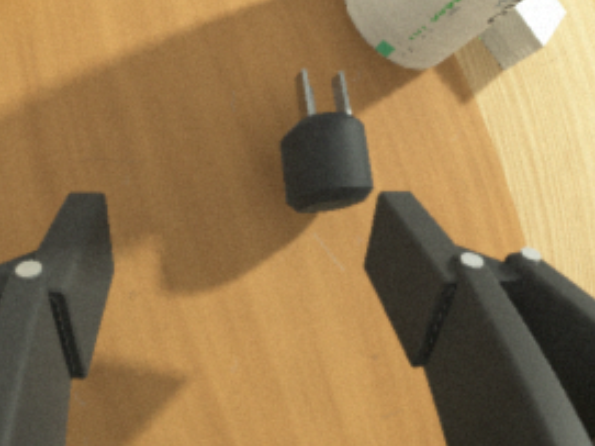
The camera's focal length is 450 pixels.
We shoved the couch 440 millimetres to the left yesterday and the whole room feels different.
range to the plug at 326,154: 121 millimetres
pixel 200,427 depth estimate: 127 millimetres
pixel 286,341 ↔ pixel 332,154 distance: 61 millimetres
